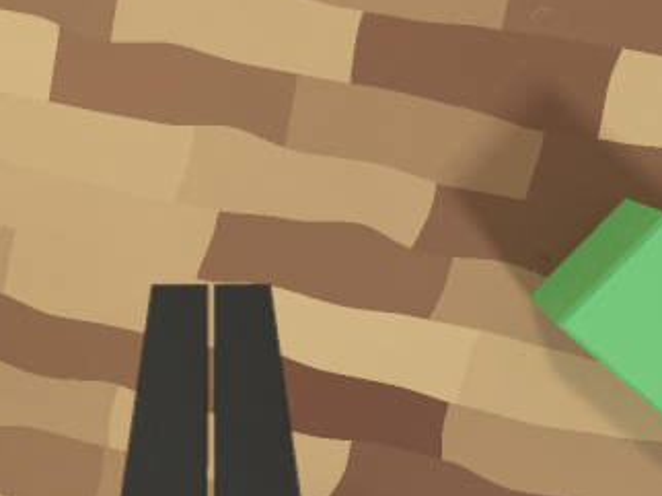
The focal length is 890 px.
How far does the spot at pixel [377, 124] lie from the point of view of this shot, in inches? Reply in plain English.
Estimated at 8 inches.
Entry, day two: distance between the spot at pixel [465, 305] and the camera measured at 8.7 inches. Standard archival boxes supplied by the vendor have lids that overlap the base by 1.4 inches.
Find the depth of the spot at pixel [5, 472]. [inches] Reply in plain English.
Depth: 8.9 inches.
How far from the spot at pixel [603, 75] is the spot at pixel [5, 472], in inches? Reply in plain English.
It comes to 7 inches.
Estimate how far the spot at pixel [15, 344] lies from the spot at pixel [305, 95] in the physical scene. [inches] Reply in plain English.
I get 3.8 inches.
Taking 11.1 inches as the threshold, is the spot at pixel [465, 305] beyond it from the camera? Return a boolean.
false
